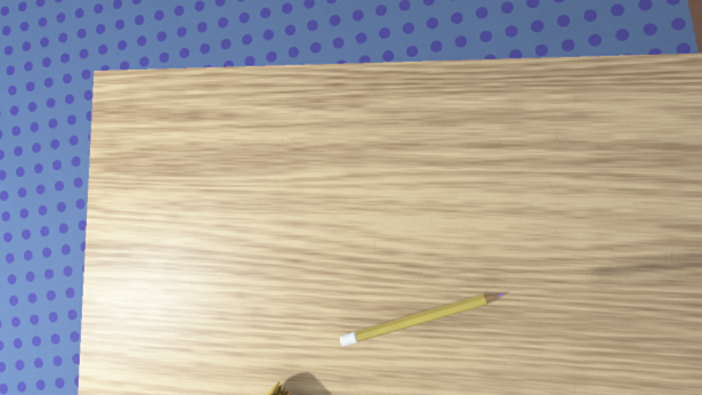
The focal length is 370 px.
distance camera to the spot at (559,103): 0.27 metres
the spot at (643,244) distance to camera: 0.25 metres
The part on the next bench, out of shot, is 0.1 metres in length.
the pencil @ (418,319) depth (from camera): 0.27 metres
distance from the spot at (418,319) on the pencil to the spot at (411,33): 0.21 metres
